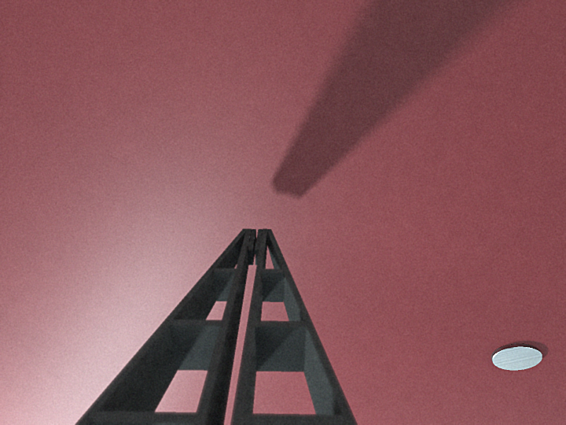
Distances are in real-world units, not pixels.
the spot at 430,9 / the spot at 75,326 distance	9.3 in
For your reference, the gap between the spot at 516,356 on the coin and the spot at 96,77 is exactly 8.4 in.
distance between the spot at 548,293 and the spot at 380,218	3.1 in
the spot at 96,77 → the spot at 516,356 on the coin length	8.4 in
